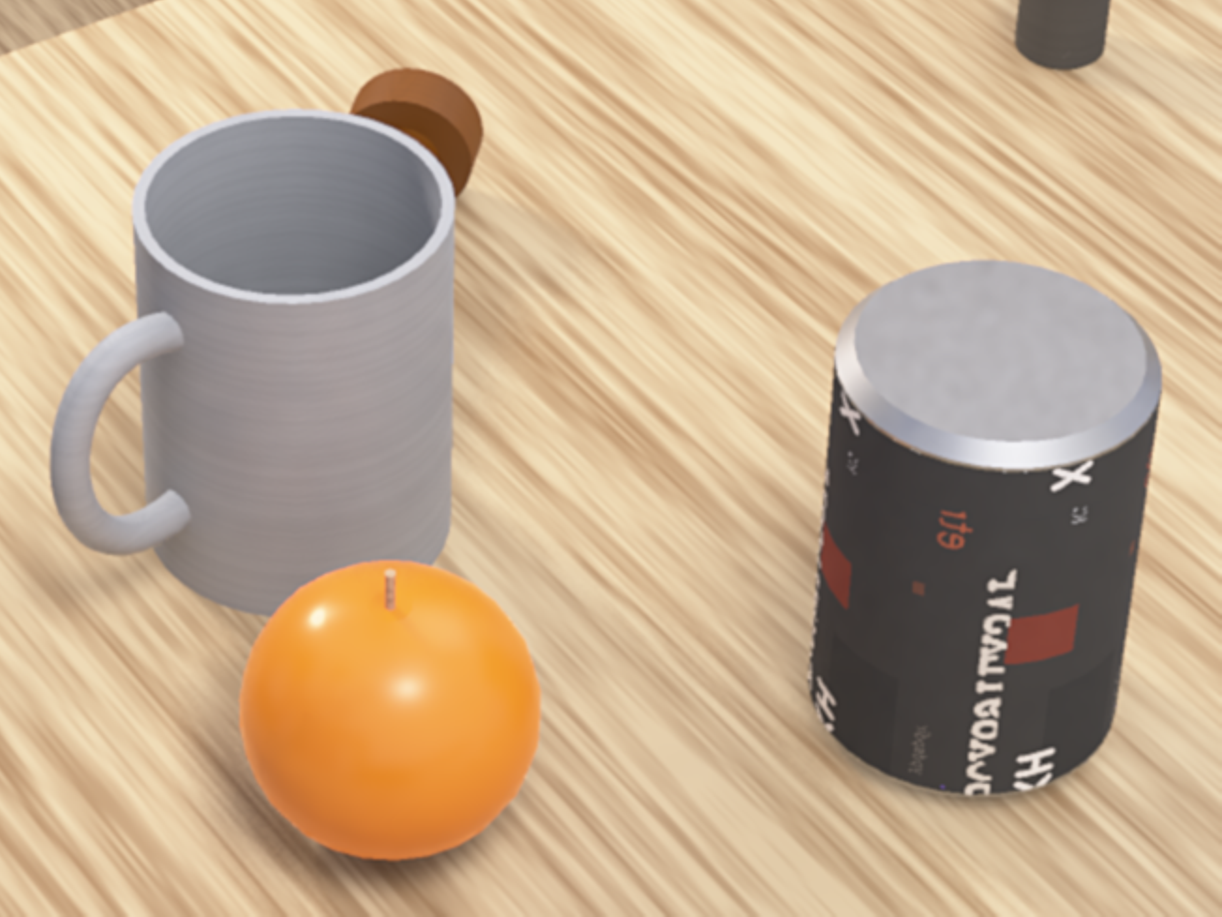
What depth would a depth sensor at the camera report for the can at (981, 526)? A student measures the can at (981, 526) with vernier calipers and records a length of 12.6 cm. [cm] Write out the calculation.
True span: about 12.6 cm (given)
Edge pixels: (962, 796), (1007, 262)
Span in pixels = sqrt((1007 - 962)^2 + (796 - 262)^2) = 536 px
Focal length: about 4200 px
Depth = focal length * true span / span in pixels = 4200 * 12.6 / 536 = 98.7 cm
